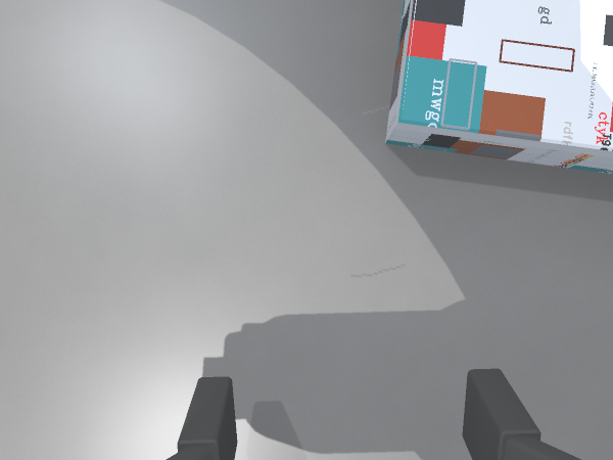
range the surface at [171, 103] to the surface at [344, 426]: 12 cm
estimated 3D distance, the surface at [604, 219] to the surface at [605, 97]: 4.3 cm
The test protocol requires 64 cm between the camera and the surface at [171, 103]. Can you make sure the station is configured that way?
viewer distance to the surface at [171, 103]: 17.1 cm
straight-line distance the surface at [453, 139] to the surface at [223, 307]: 8.9 cm
